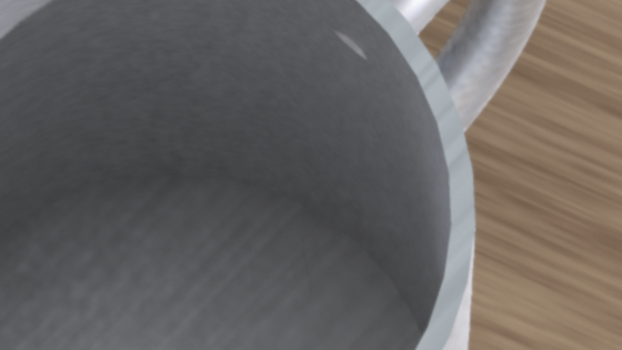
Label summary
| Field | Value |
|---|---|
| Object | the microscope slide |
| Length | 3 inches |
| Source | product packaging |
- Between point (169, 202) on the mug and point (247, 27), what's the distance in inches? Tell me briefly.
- About 2.9 inches, straight-line.
